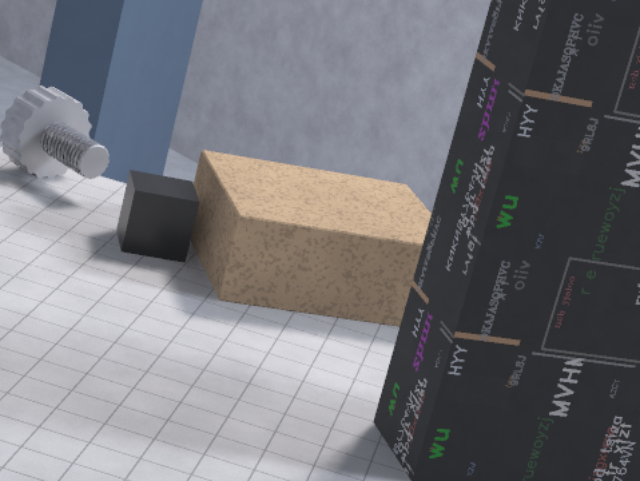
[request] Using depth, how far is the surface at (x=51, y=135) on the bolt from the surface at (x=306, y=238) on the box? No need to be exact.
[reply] About 7 inches
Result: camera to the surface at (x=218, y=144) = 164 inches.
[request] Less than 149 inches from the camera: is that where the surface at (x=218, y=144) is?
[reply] No
